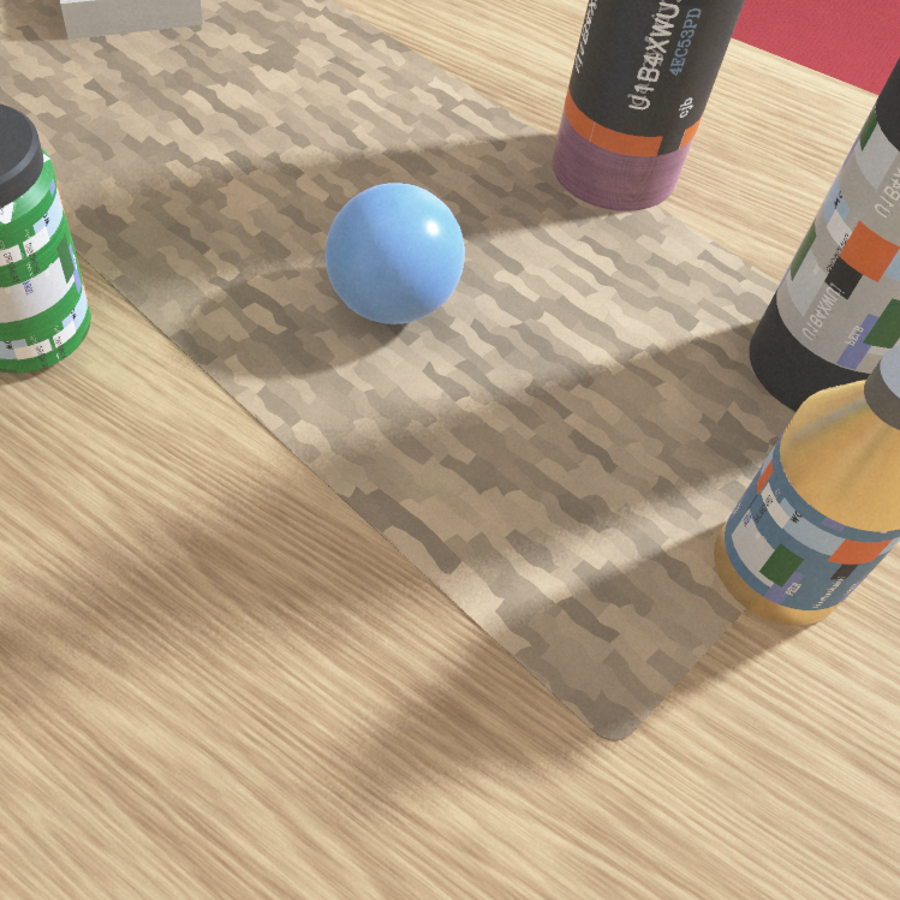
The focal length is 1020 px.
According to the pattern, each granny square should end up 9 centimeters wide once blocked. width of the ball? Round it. 7 centimeters
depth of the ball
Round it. 49 centimeters
